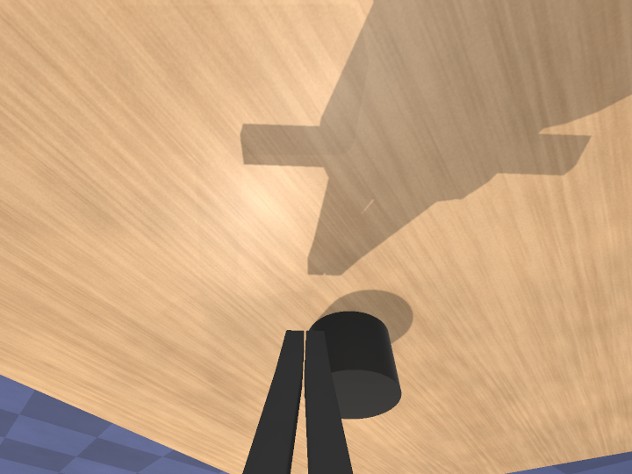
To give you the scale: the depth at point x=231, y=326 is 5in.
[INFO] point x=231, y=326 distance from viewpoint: 5in
